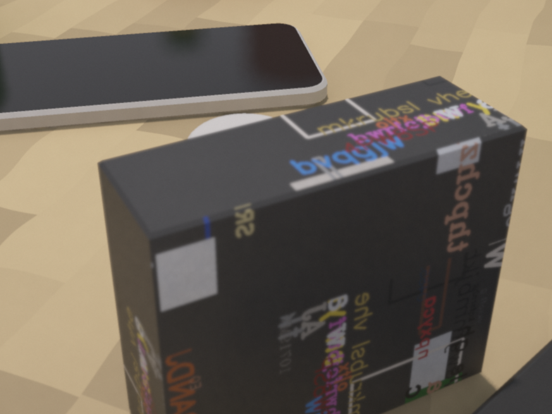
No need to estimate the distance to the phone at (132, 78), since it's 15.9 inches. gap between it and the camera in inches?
15.9 inches
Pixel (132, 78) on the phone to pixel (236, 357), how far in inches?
9.3 inches
